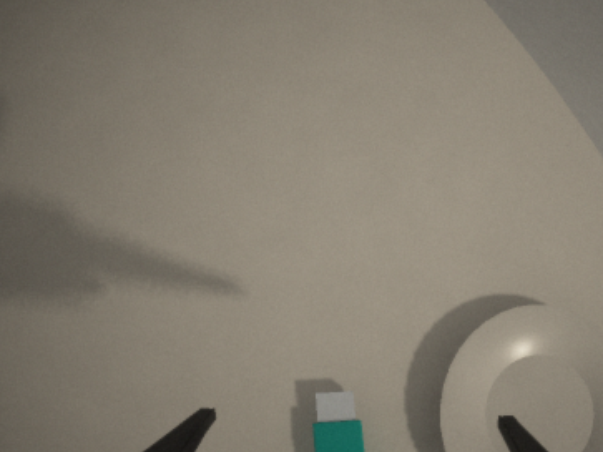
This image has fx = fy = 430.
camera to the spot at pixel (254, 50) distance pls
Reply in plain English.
Seen from the camera, the spot at pixel (254, 50) lies at a depth of 0.4 m.

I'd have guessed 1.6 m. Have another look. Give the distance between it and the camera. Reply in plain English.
The camera depth at the spot at pixel (254, 50) is 0.4 m.

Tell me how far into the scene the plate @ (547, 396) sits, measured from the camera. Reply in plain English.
The camera sees the plate @ (547, 396) at a depth of 0.22 m.

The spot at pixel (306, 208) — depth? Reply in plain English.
Seen from the camera, the spot at pixel (306, 208) lies at a depth of 0.3 m.

